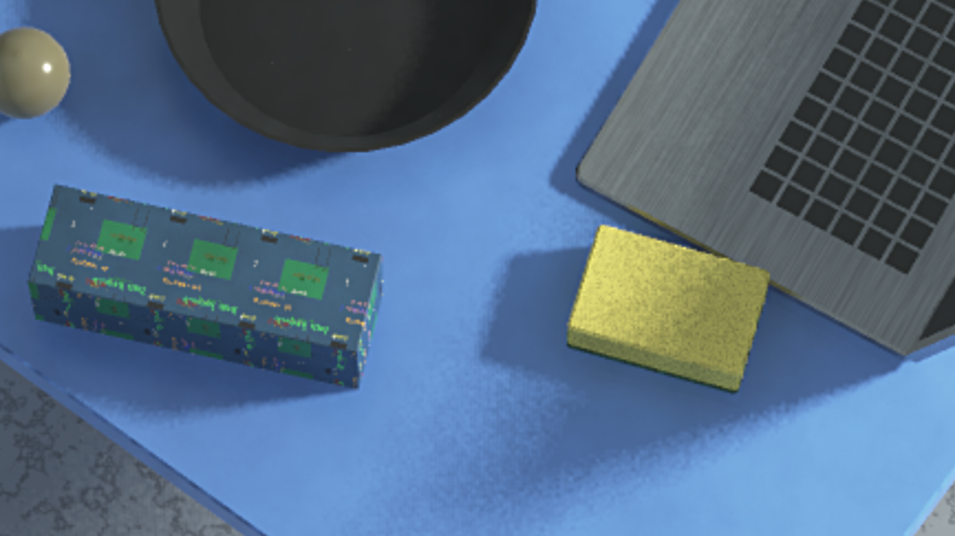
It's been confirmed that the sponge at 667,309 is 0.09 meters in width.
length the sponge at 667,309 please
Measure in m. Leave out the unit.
0.13
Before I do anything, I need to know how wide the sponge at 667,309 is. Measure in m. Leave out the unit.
0.09
